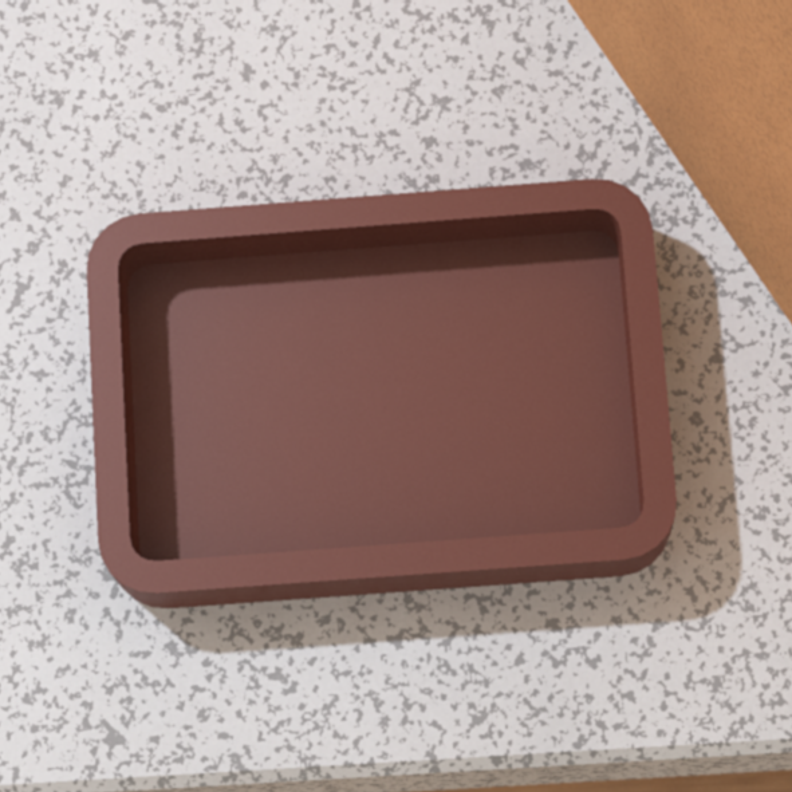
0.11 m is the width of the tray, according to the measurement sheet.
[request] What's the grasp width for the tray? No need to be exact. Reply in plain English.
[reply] 0.11 m wide.
